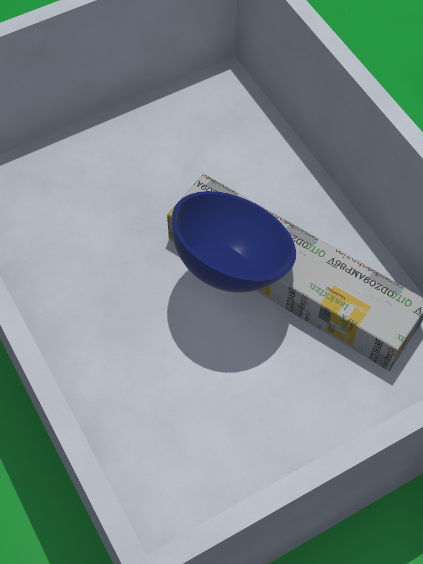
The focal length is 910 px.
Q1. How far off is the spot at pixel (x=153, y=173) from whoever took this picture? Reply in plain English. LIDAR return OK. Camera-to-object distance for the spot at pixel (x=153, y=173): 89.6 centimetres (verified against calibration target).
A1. Relative to the camera, the spot at pixel (x=153, y=173) sits at a depth of 89.6 centimetres.

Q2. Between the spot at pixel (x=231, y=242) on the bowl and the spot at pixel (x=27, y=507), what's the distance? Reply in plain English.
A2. The straight-line distance between the spot at pixel (x=231, y=242) on the bowl and the spot at pixel (x=27, y=507) is 27.9 centimetres.

